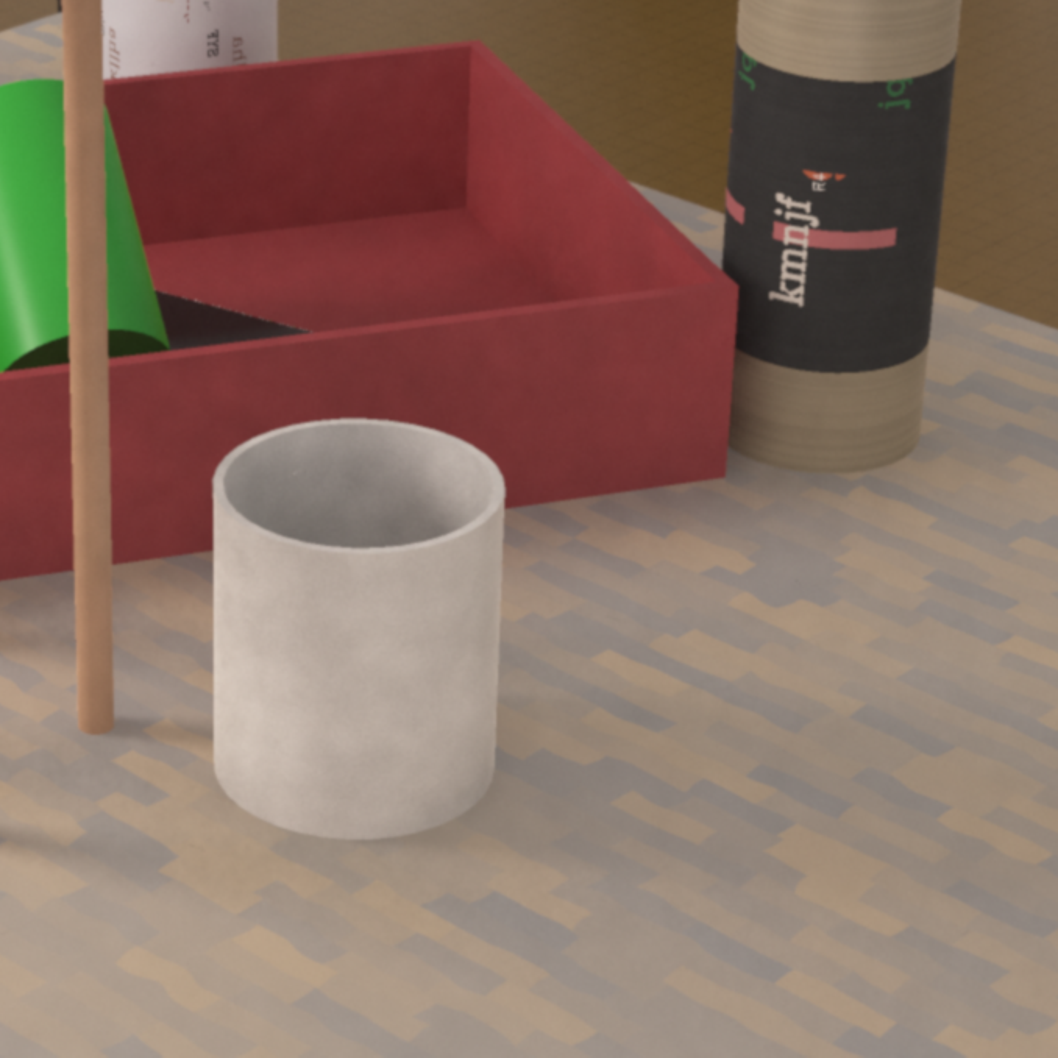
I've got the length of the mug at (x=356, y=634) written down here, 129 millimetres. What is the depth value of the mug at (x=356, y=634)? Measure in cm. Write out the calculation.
Actual span ≈ 12.9 cm (your figure)
Endpoints: (358, 420), (358, 838)
Span in the image = 838 − 420 = 418 px
Focal length ≈ 3490 px
Distance from the camera = focal length × actual span / span in the image = 3490 × 12.9 / 418 = 107.7 cm
